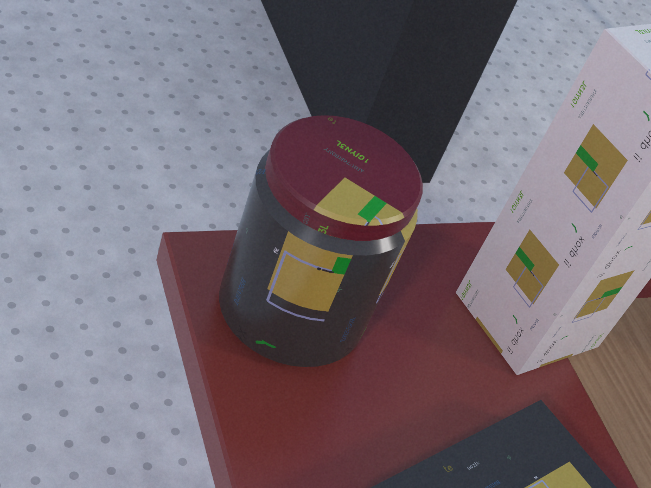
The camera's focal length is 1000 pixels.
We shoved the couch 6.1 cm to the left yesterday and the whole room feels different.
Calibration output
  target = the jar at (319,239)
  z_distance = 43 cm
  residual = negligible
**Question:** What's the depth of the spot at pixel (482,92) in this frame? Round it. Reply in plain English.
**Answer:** It's 180 cm away.

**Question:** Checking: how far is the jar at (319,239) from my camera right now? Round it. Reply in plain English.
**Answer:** The answer is 43 cm.

